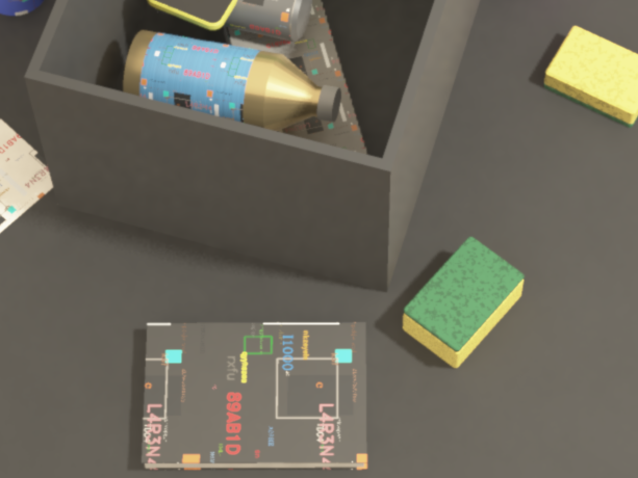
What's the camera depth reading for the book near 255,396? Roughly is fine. roughly 1.9 meters
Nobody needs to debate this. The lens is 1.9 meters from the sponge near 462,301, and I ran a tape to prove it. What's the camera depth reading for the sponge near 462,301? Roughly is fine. 1.9 meters
